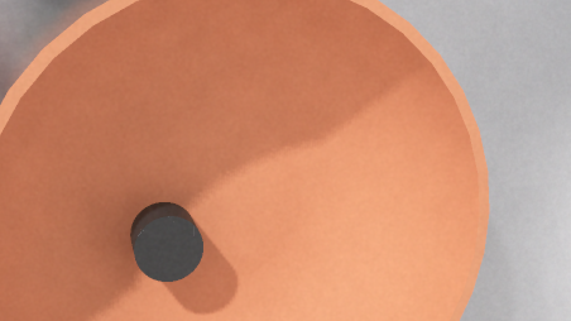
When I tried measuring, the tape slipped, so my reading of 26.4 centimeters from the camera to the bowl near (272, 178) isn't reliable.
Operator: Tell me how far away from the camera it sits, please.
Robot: 21.1 centimeters
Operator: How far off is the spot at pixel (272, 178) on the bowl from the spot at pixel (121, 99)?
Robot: 5.2 centimeters
